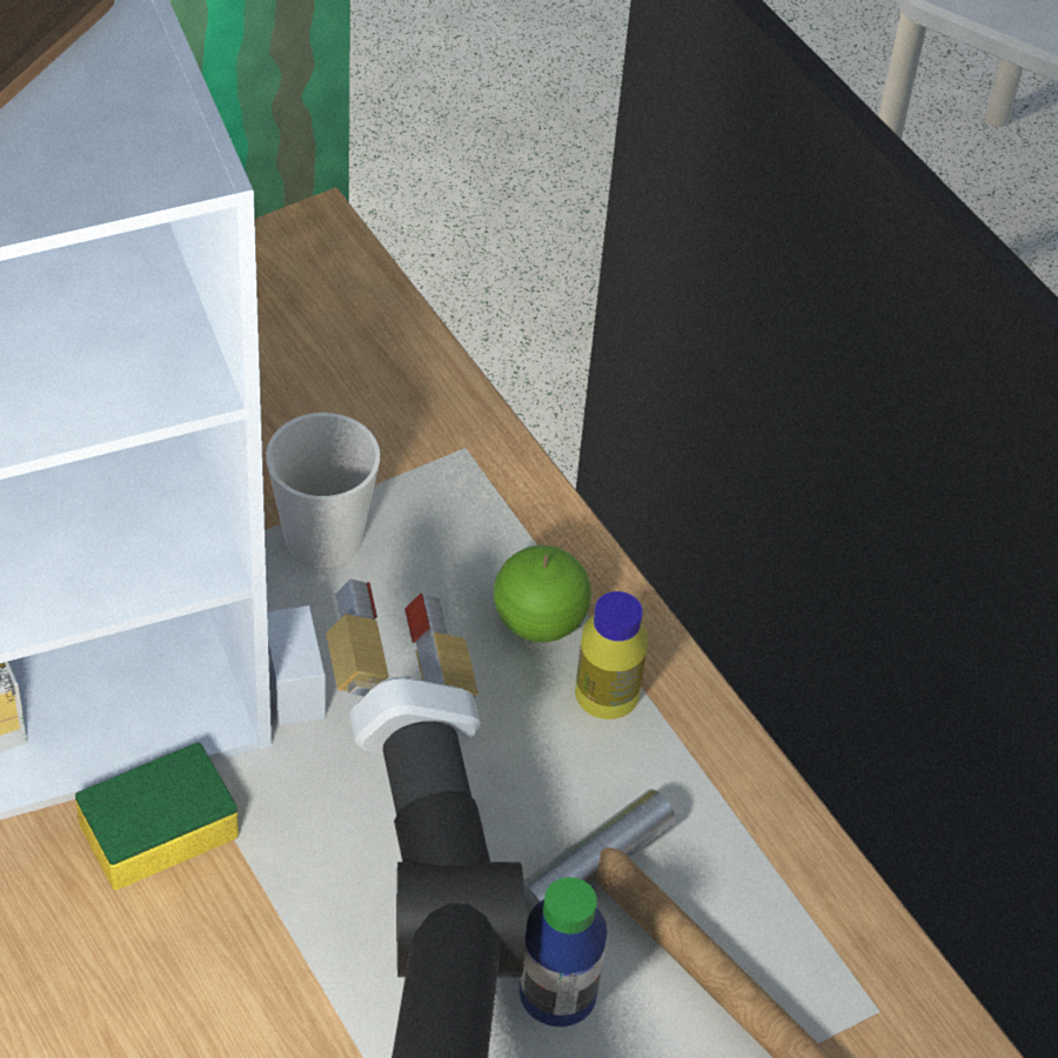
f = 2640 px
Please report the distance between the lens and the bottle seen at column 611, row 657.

About 1.68 m.

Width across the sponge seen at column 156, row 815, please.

Just about 0.06 m.

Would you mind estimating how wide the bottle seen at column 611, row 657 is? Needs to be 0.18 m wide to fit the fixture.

Around 0.04 m across.

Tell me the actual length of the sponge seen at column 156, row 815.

0.09 m end to end.

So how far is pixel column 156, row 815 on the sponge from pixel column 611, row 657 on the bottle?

approx 0.3 m

